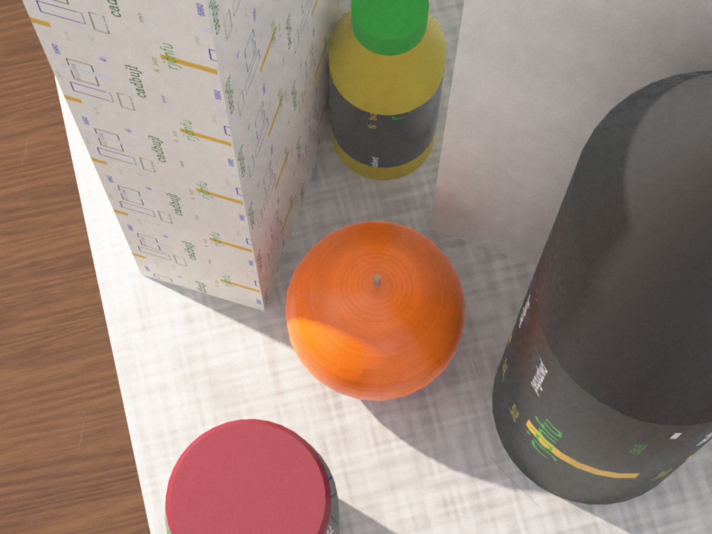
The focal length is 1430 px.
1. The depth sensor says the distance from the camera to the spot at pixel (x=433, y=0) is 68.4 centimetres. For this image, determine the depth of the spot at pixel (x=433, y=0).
It's 68.4 centimetres, as stated.
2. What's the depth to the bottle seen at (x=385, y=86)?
The depth is 57 centimetres.
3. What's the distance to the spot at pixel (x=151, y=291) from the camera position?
The depth is 63.6 centimetres.
